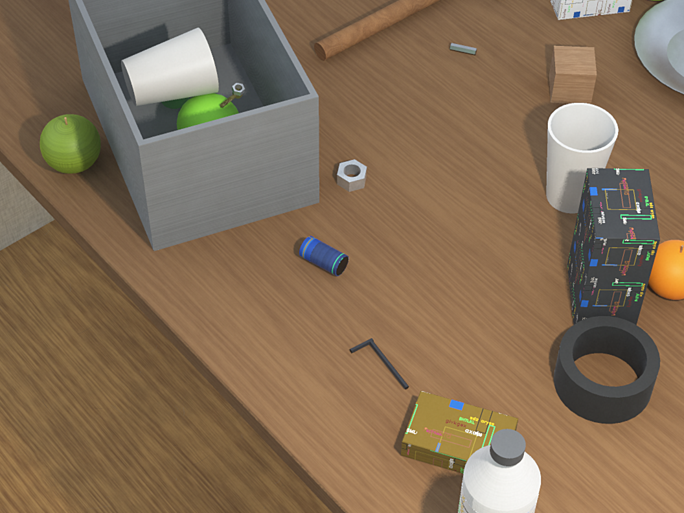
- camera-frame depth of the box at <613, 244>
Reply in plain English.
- 1.43 m.
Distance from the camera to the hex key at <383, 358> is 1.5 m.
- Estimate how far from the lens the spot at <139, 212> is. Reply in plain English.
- The depth is 1.62 m.
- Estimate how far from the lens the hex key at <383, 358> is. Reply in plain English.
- The depth is 1.5 m.
